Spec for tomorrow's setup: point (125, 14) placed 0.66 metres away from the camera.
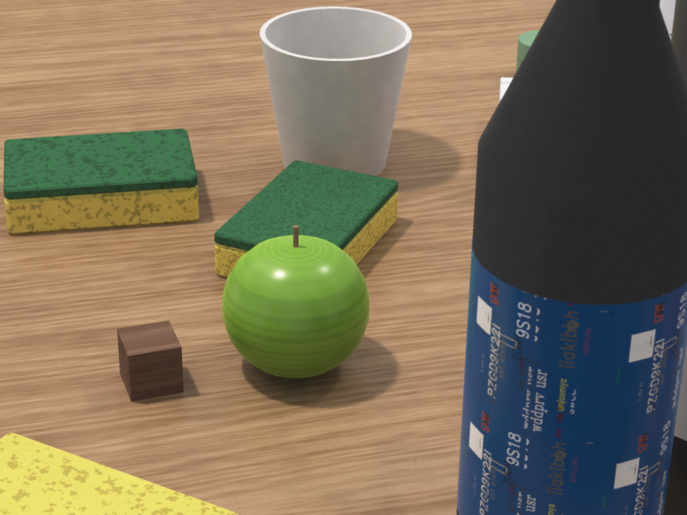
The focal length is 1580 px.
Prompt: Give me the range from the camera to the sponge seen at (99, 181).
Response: Close to 0.853 metres.

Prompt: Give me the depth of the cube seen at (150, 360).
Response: Its depth is about 0.711 metres.

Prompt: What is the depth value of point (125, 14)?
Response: Looks like 1.161 metres.

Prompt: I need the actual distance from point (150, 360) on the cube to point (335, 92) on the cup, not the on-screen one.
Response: Close to 0.231 metres.

